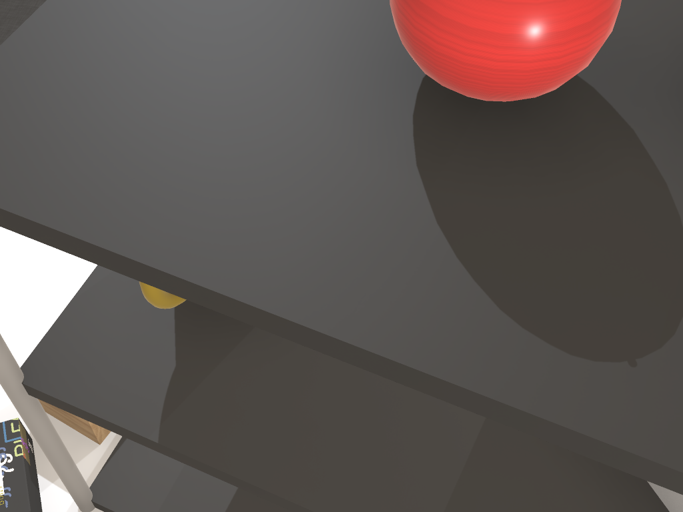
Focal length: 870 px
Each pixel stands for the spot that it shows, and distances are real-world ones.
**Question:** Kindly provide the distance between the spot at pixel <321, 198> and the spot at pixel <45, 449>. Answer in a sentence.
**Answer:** The distance from the spot at pixel <321, 198> to the spot at pixel <45, 449> is 0.285m.

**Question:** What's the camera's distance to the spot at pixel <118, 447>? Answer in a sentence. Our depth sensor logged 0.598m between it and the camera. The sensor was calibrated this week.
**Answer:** Seen from the camera, the spot at pixel <118, 447> lies at a depth of 0.598m.

